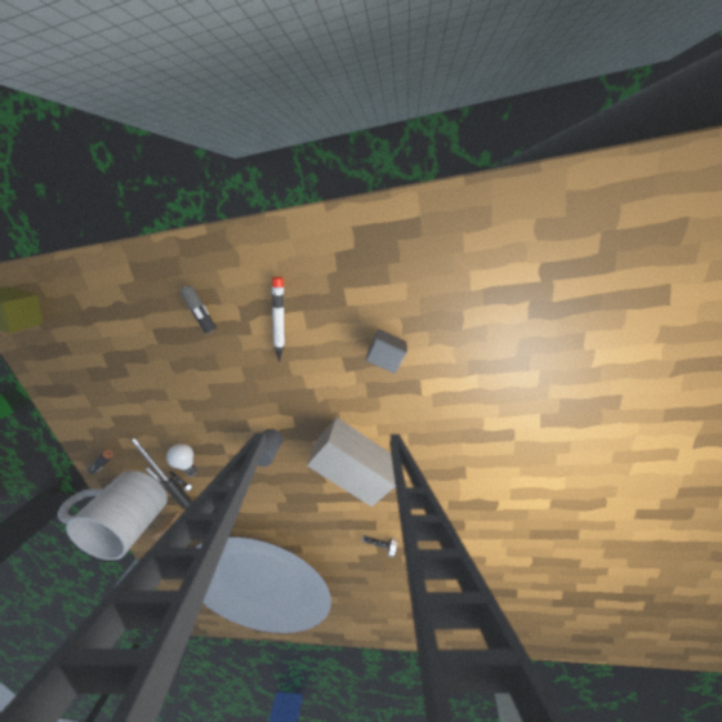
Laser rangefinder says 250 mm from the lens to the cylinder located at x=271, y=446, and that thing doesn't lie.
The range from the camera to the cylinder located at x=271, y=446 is 250 mm.
